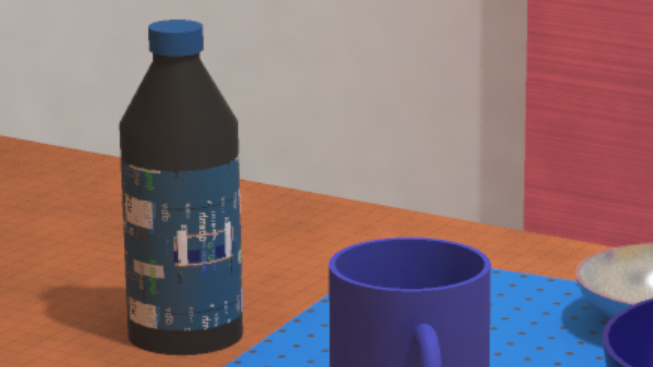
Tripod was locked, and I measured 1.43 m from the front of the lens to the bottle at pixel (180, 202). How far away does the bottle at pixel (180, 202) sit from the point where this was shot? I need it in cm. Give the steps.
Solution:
Distance from the camera: about 143.0 cm, as given
Answer: 143.0 cm
